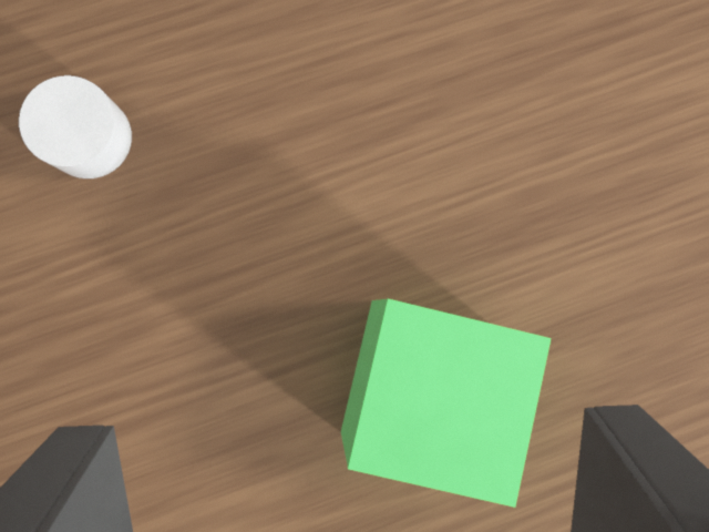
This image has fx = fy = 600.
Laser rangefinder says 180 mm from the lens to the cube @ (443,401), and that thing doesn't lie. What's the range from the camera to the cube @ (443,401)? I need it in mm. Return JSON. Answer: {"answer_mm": 180}
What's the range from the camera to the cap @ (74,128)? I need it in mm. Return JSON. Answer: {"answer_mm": 209}
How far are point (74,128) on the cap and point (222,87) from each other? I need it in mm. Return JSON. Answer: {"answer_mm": 57}
